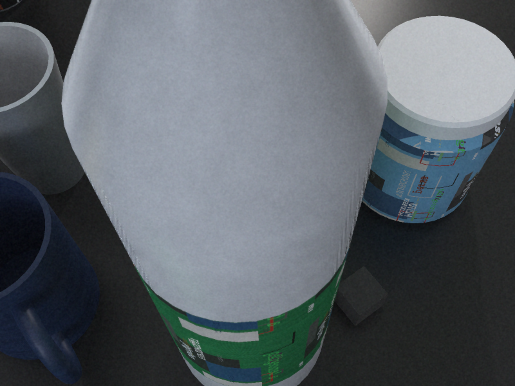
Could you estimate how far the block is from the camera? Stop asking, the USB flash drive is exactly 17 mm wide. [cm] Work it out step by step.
Physical span ~ 2.7 cm
Opposite edges: (342, 309), (377, 281)
Span in the image = sqrt((377 - 342)**2 + (309 - 281)**2) = 45 px
Focal length ~ 610 px
Distance from the camera = focal length * physical span / span in the image = 610 * 2.7 / 45 = 36.6 cm
